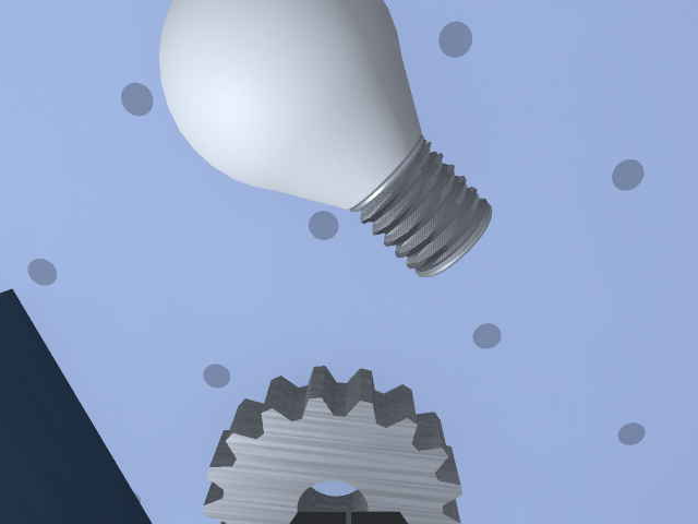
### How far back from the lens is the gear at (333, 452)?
3.1 in

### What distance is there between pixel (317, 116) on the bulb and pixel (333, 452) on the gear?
2 in

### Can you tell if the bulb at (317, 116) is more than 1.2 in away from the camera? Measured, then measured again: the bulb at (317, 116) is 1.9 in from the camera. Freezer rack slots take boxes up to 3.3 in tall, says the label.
yes

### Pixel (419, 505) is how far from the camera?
3.1 in

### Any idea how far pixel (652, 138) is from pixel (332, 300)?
1.9 in

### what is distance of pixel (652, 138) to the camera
2.8 in

